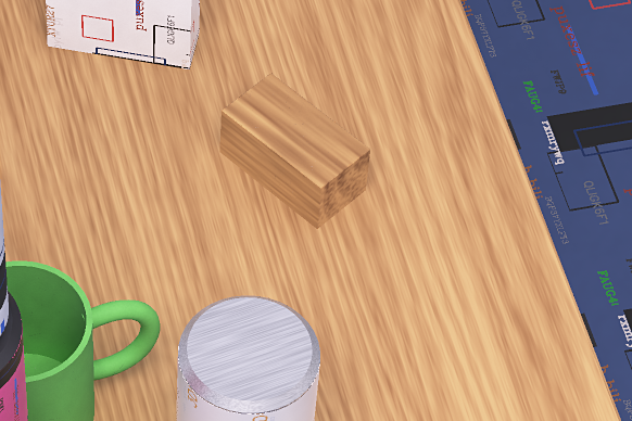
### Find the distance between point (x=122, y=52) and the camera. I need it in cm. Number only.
145.9

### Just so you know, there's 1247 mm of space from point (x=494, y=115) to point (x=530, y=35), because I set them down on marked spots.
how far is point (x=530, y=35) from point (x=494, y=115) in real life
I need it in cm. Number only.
124.7

